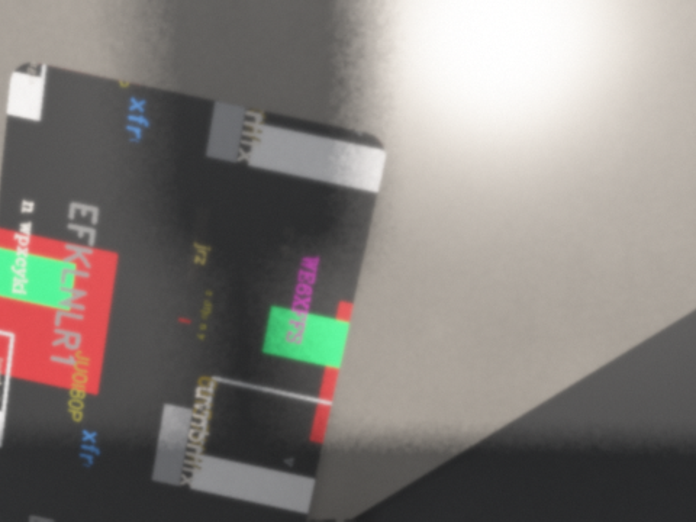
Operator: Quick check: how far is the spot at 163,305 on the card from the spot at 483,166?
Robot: 0.051 m.
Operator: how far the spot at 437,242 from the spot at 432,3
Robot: 0.033 m.
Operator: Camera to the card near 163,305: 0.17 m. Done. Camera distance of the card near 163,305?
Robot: 0.17 m.
